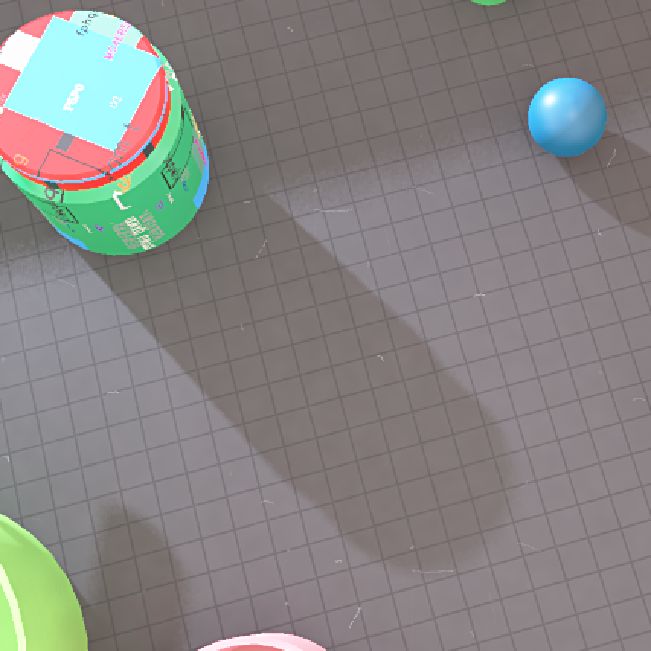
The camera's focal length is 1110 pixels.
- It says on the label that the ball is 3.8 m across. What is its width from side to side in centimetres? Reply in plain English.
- That 3.8 m doesn't fit this picture. I'd estimate 3.8 cm.
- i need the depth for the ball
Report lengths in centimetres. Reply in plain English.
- 54.8 cm or so.
